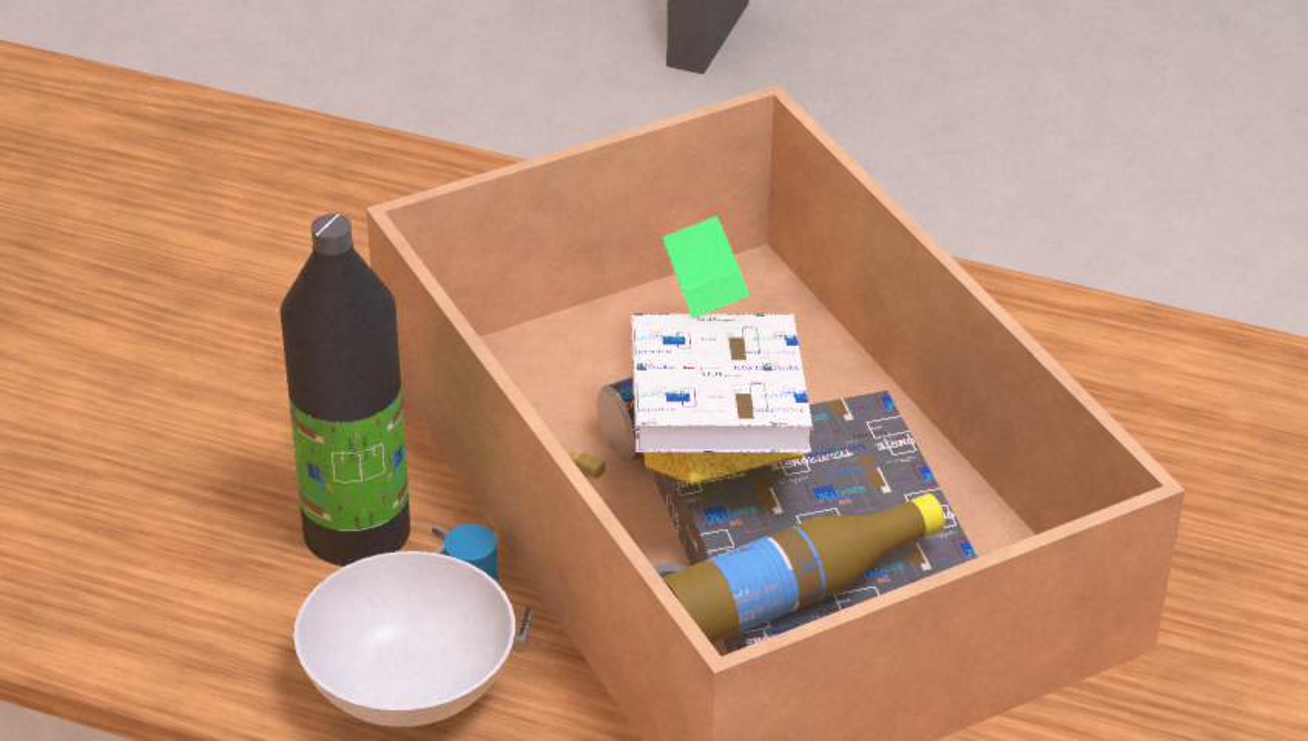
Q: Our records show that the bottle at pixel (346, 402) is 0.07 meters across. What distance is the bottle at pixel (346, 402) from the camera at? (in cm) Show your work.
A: True size = 7.0 cm, as given
Edges: (289, 393), (399, 385)
Size in pixels = sqrt((399 - 289)^2 + (393 - 385)^2) = 110 px
Focal length ≈ 2660 px
Depth = focal length * true size / size in pixels = 2660 * 7.0 / 110 = 169.3 cm
